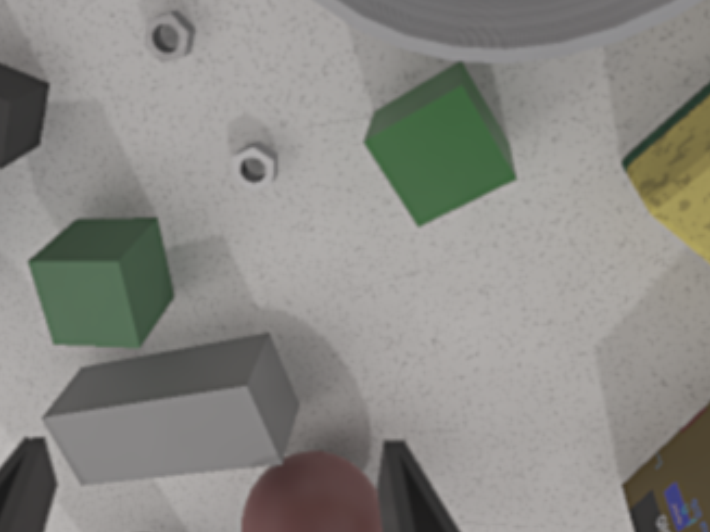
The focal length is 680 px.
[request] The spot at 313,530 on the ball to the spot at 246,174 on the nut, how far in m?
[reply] 0.116 m
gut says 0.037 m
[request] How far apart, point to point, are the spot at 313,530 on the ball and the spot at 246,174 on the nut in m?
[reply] 0.116 m
